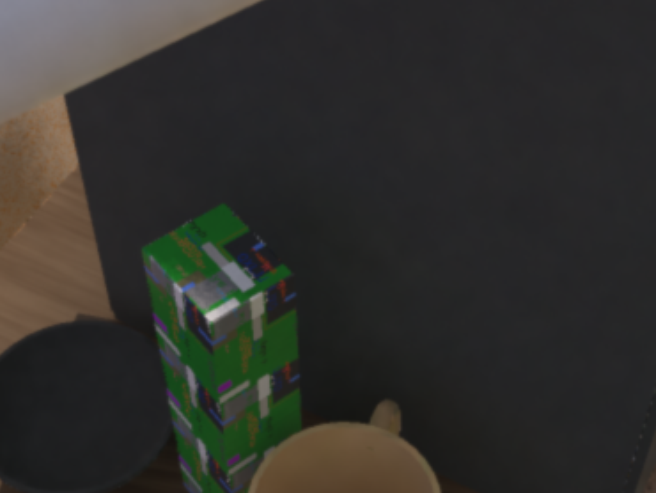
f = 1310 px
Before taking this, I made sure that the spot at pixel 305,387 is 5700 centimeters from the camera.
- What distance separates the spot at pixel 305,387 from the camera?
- Roughly 71.4 centimeters. The 5700 centimeters figure must have the wrong number or unit.
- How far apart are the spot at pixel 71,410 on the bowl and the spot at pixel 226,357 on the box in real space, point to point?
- Approx. 21.1 centimeters.
